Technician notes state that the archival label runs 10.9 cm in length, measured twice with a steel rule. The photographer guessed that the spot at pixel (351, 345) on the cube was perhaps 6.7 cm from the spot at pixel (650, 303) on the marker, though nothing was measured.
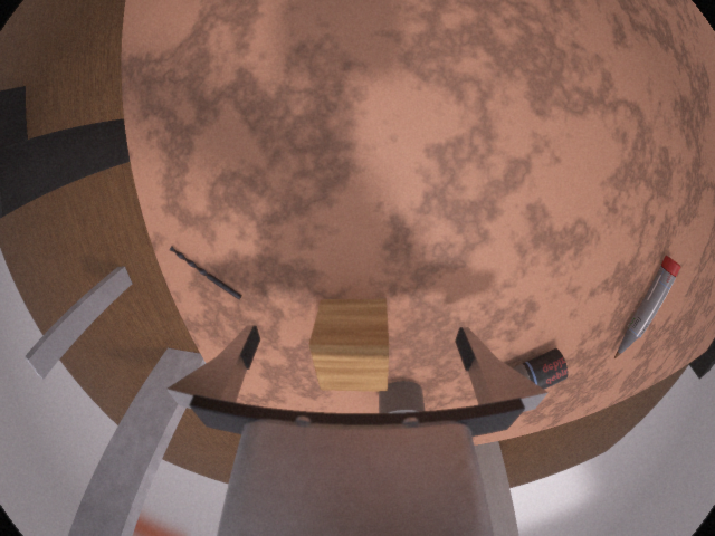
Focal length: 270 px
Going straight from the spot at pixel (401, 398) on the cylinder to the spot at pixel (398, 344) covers 4.2 cm.
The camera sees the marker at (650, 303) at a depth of 12.1 cm.
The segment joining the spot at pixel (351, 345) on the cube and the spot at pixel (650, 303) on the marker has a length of 24.4 cm.
